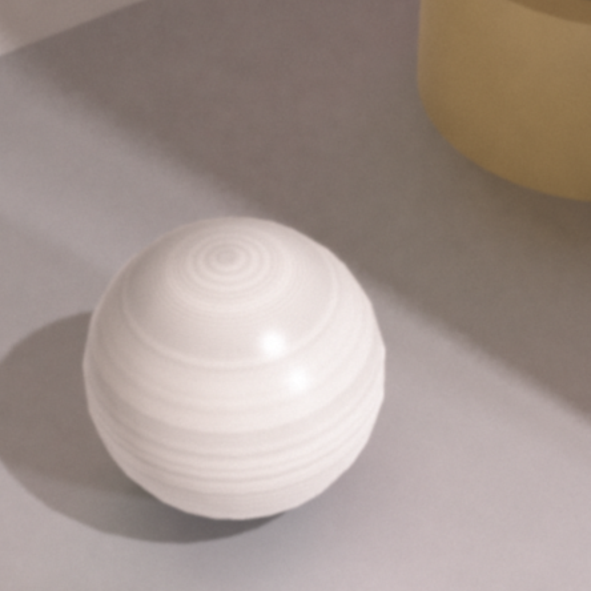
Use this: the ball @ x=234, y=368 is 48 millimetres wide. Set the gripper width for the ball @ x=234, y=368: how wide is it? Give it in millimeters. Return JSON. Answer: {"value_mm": 48}
